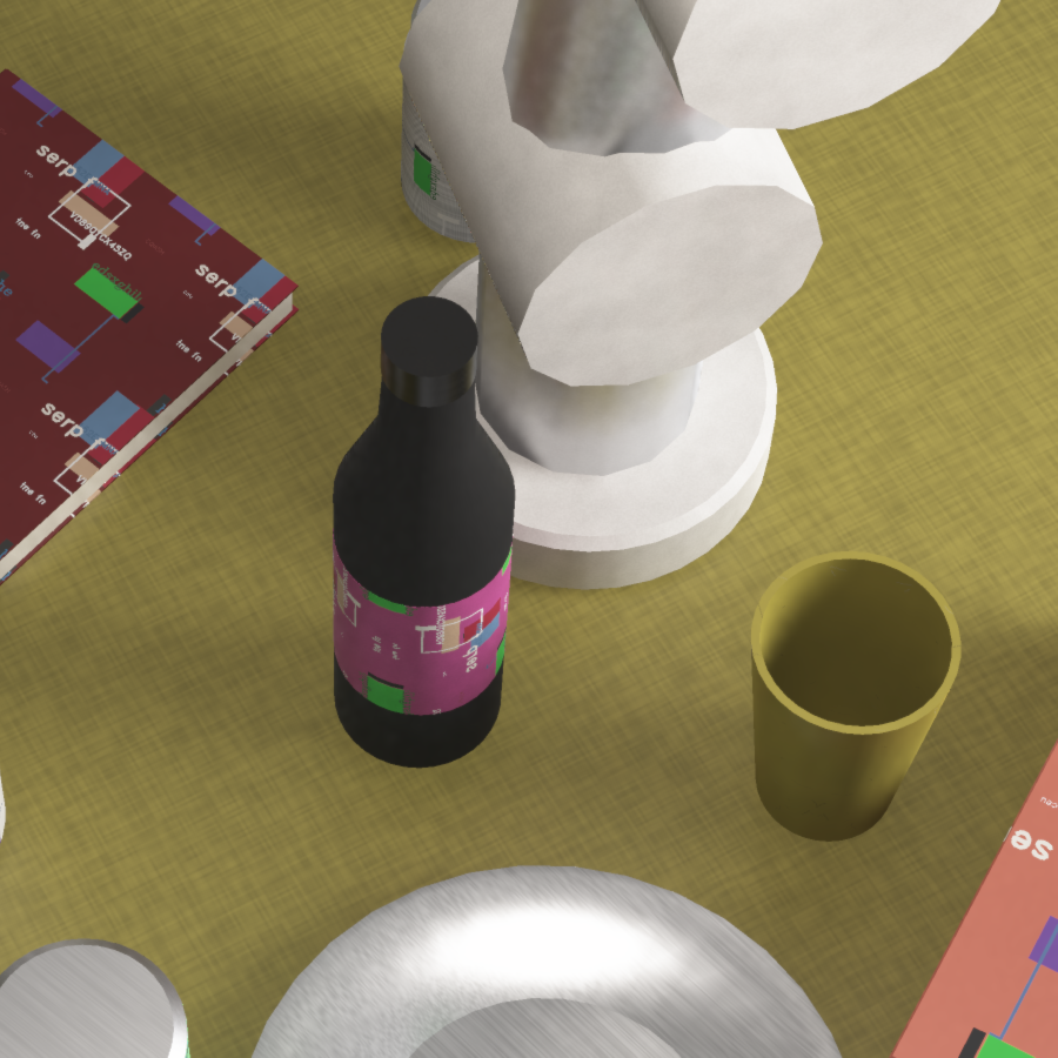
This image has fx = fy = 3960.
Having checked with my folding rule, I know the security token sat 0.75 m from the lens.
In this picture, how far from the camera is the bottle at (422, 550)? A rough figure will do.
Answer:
About 1.3 m
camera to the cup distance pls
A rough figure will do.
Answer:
About 1.4 m
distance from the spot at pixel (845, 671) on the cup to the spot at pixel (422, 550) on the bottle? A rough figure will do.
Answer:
About 0.2 m
